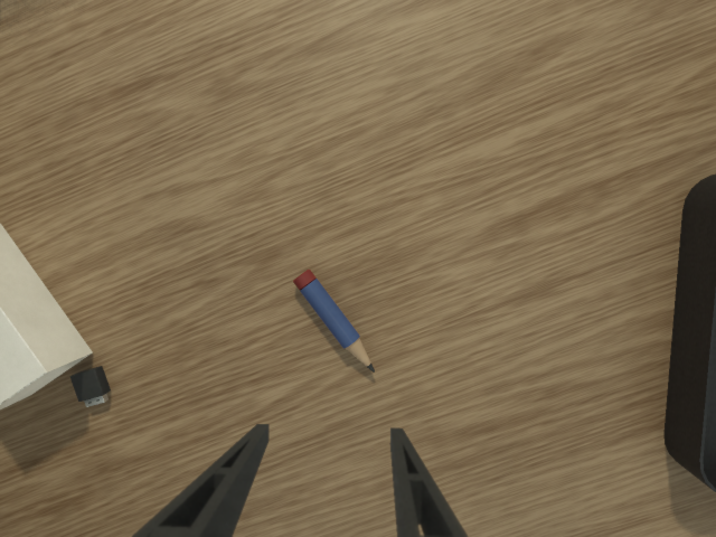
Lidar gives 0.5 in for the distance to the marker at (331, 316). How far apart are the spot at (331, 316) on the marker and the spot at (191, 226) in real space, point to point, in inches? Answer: 5.7 in.
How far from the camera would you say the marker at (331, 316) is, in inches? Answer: I think there's been a mix-up: it looks like 14.2 in, not 0.5 in.
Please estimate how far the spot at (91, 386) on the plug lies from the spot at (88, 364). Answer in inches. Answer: 0.9 in.
